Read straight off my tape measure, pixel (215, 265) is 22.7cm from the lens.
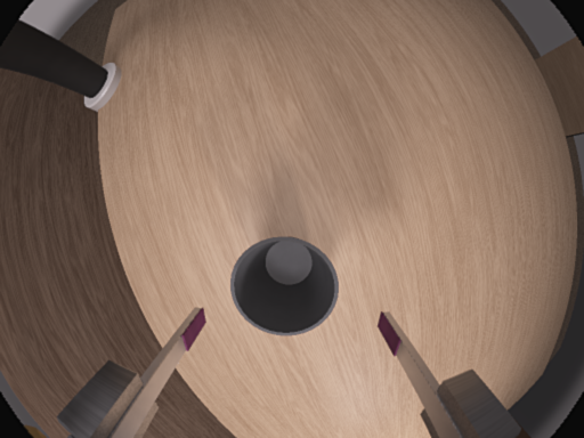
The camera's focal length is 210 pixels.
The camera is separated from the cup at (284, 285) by 21.8cm.
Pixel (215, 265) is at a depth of 22.7cm.
